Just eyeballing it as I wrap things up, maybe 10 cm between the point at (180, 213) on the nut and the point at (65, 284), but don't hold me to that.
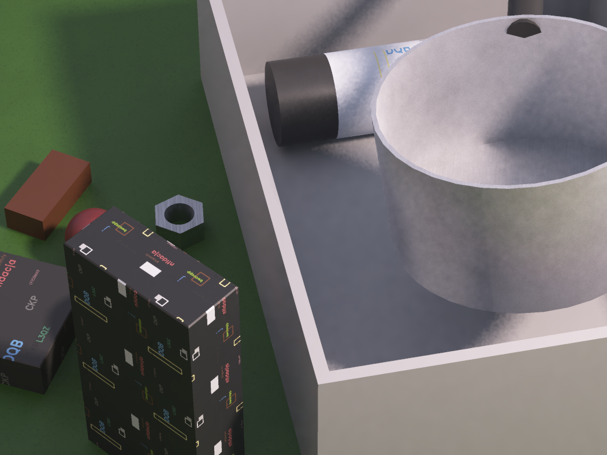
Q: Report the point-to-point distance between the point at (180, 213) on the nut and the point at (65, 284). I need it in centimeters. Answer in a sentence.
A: Taking depth into account, the point at (180, 213) on the nut and the point at (65, 284) are 11.1 cm apart.
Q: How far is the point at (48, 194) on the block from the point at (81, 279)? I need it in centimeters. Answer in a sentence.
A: From the point at (48, 194) on the block to the point at (81, 279) it is 24.8 cm.
